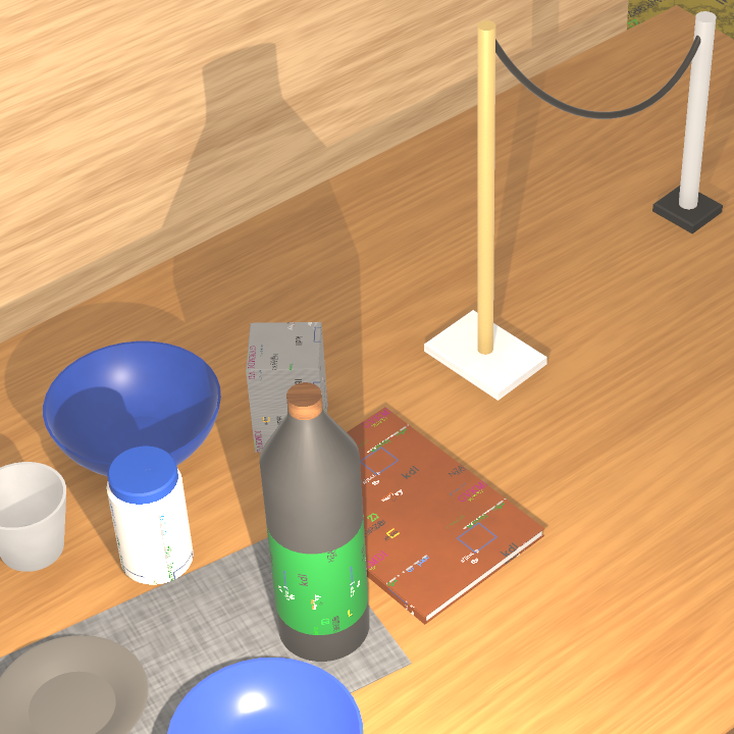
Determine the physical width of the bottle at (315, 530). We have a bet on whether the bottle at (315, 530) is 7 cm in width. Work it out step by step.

Depth ≈ 173.3 cm
Edge pixels: (267, 527), (363, 516)
Span in the image = √((363 − 267)² + (527 − 516)²) = 97 px
Focal length ≈ 1940 px
Real span = depth × span in the image ÷ focal length = 173.3 × 97 ÷ 1940 = 8.7 cm
